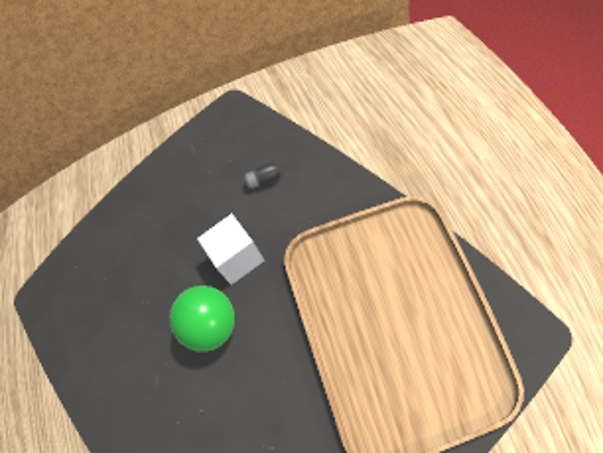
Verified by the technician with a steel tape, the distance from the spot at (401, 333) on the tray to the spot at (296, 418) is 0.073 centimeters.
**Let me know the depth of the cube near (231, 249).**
38.5 centimeters

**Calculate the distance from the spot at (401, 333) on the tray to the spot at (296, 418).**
That 0.073 centimeters doesn't fit this picture. I'd estimate 11.9 centimeters.

